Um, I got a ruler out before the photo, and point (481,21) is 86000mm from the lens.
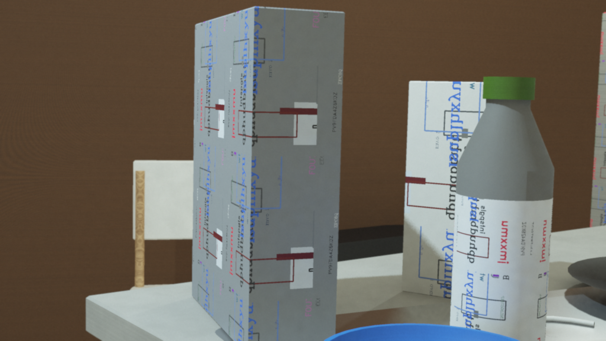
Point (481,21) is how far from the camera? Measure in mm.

Roughly 3446mm. The 86000mm figure must have the wrong number or unit.

